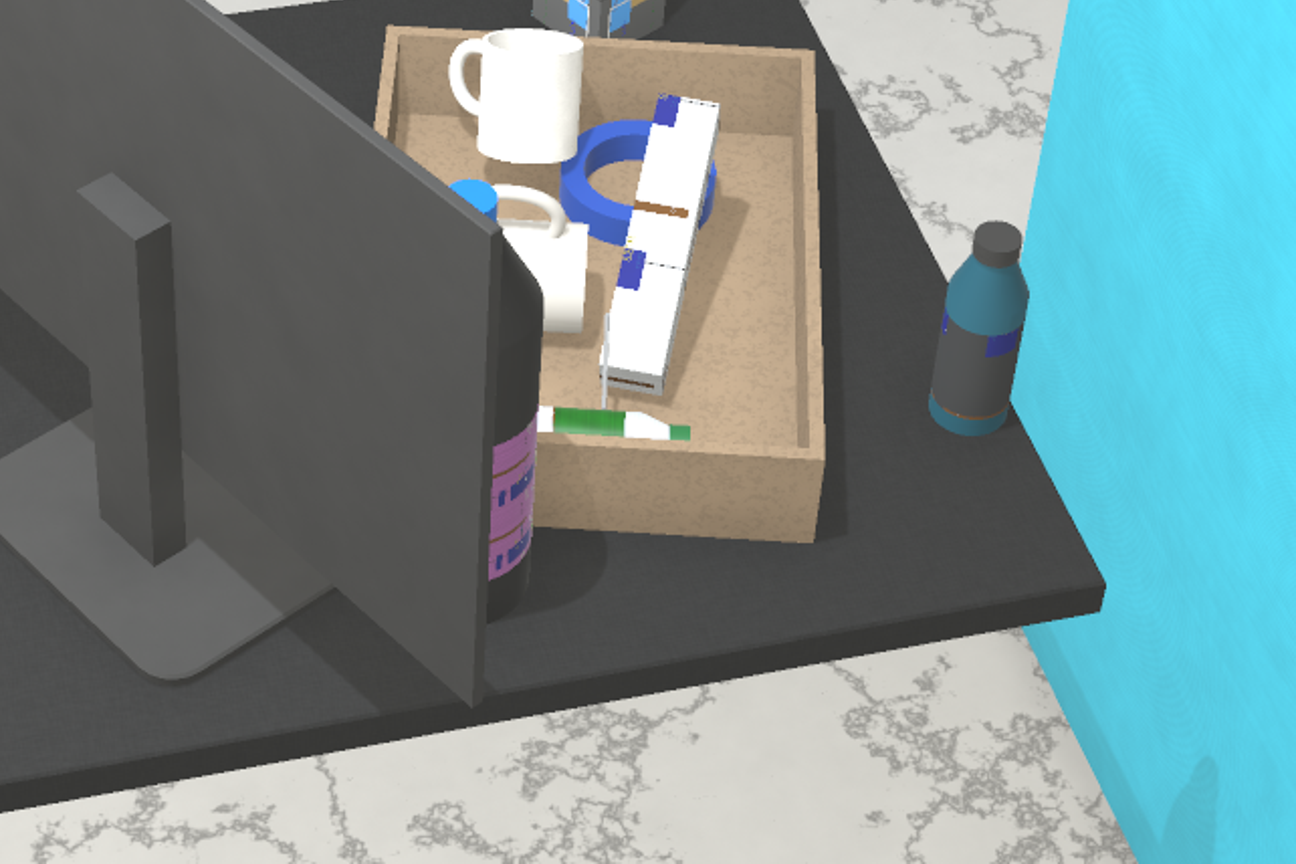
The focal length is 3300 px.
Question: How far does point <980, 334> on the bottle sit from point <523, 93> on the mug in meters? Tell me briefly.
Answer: About 0.36 metres apart.

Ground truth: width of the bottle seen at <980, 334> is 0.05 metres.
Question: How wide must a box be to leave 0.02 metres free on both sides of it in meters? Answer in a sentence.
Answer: That would be 0.09 metres.

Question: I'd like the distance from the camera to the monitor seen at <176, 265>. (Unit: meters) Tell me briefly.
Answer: 1.95 metres.

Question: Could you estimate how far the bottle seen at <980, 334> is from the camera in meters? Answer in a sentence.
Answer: It's 2.17 metres away.

